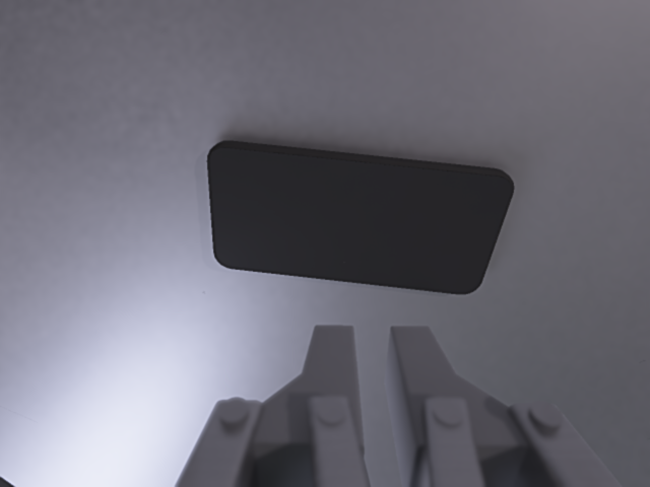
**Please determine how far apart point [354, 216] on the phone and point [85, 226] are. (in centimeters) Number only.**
15.7

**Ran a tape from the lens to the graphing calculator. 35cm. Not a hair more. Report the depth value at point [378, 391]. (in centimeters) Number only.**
26.9

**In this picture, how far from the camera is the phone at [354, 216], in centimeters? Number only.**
19.5

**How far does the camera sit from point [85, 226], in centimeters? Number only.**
22

